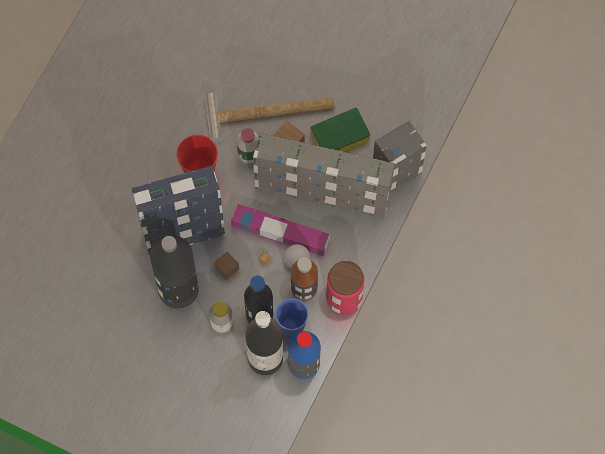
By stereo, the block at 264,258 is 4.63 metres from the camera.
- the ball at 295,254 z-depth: 4.59 metres.
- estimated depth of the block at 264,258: 4.63 metres.
